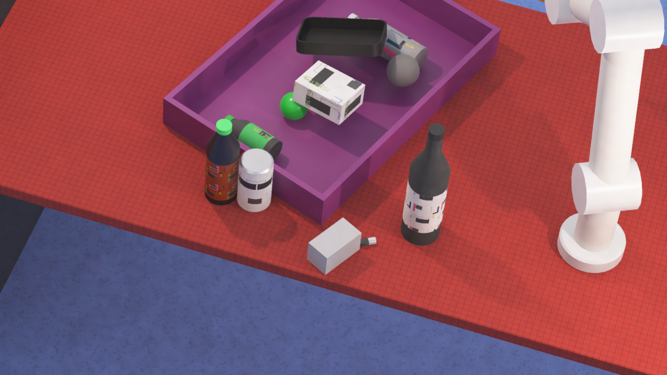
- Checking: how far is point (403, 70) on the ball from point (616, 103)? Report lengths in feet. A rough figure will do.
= 2
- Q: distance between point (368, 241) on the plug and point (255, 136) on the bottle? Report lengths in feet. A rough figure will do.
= 1
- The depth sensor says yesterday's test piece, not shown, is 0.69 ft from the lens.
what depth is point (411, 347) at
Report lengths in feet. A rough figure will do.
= 16
